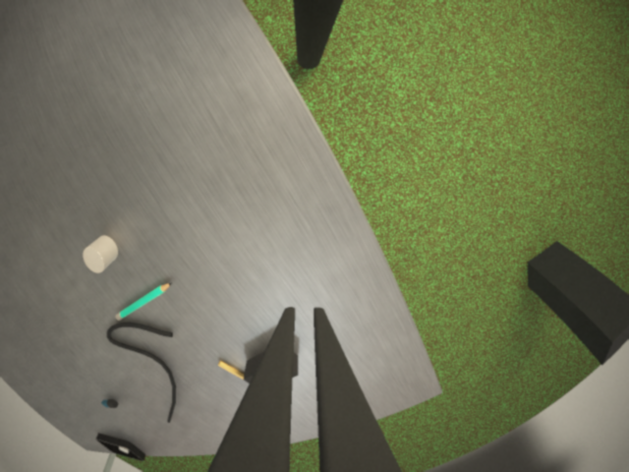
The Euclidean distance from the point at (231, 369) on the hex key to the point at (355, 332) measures 14.8 centimetres.
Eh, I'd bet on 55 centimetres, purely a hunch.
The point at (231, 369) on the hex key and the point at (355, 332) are 14.8 centimetres apart.
